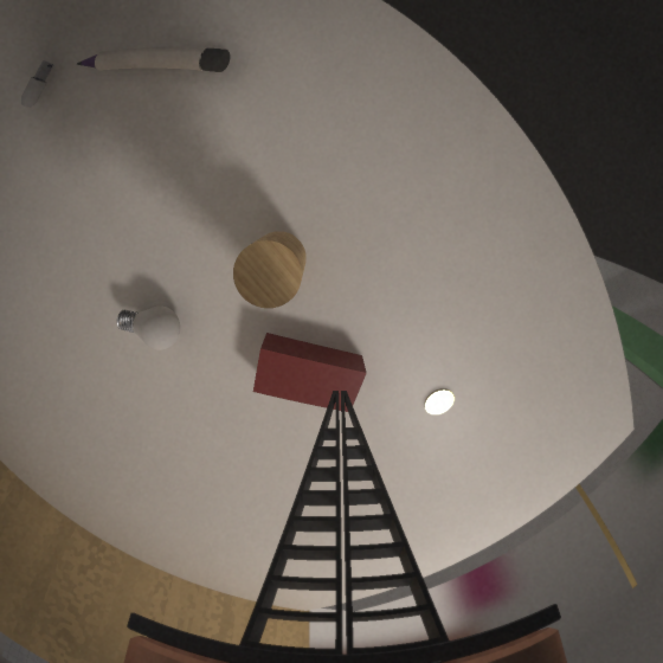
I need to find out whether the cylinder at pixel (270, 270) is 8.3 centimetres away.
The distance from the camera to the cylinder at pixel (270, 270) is 12.3 centimetres.
